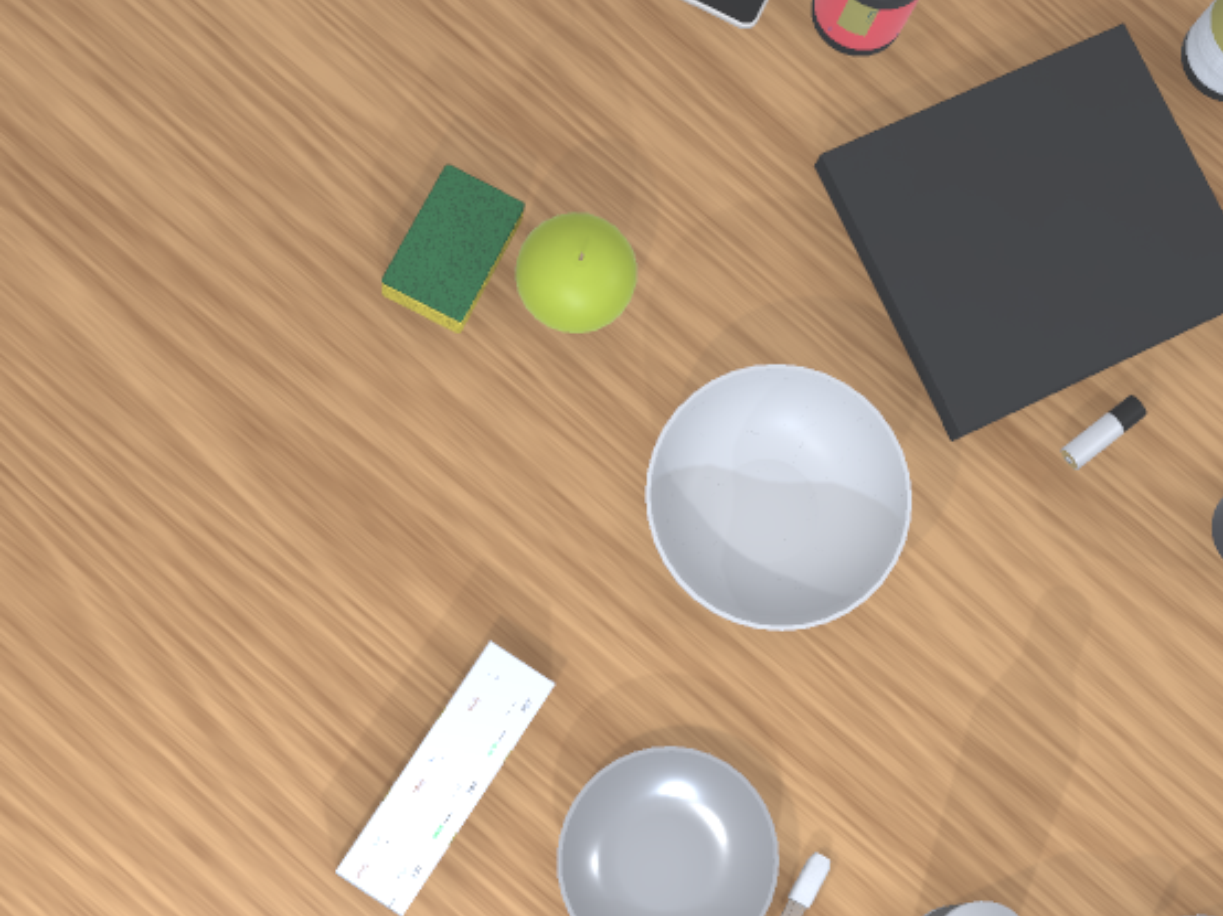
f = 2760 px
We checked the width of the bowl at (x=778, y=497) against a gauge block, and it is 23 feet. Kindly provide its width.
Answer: That 23 feet doesn't fit this picture. I'd estimate 0.6 feet.
